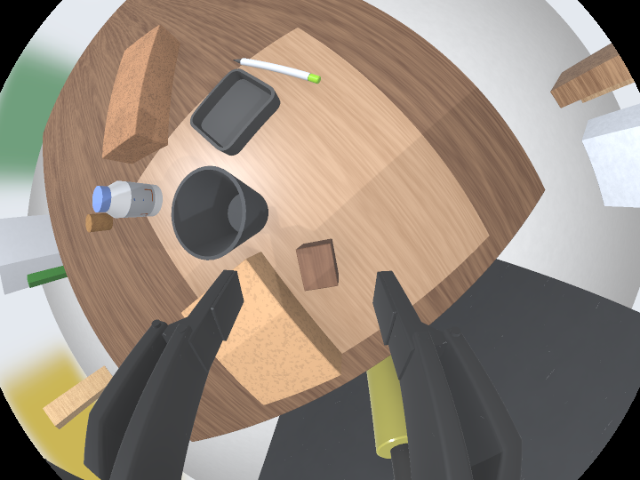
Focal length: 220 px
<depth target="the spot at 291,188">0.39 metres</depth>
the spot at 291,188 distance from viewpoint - 0.39 metres
